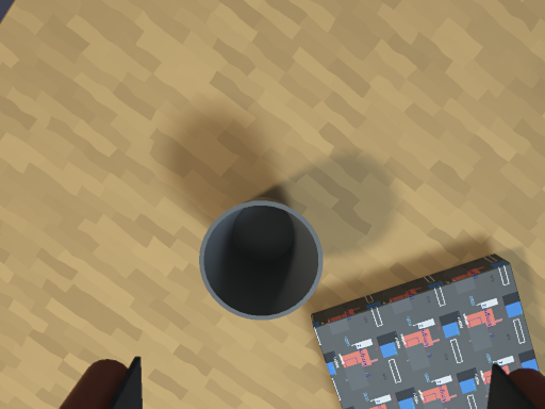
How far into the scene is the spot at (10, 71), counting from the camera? That's 36.1 centimeters.
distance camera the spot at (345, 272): About 39 centimeters from the camera.
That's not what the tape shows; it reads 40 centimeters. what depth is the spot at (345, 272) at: 40 centimeters from the camera.
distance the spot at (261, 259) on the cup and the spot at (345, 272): Straight line: 7.2 centimeters.
